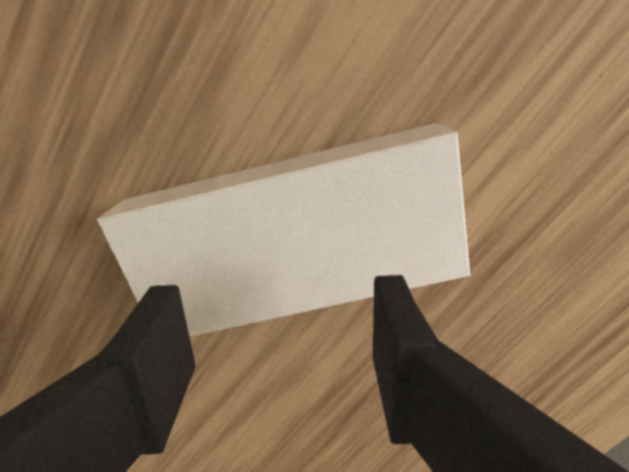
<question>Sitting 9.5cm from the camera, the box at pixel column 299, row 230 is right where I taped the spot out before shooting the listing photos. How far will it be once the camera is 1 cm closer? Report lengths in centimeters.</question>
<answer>That comes to 8.5 cm.</answer>
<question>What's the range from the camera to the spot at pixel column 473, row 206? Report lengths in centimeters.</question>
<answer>Depth: 11.2 cm.</answer>
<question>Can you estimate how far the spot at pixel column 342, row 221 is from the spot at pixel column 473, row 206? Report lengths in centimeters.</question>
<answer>I get 4.3 cm.</answer>
